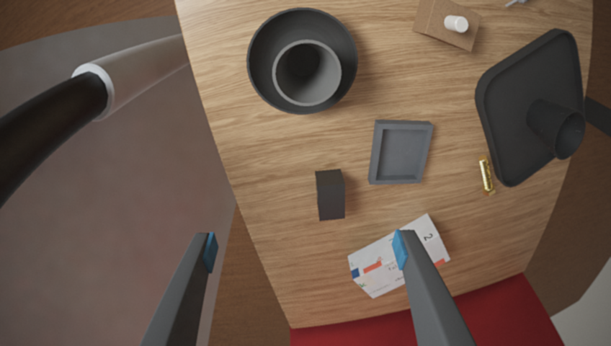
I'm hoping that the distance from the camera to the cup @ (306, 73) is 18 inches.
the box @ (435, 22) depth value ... 11.1 inches
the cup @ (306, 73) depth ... 13.6 inches
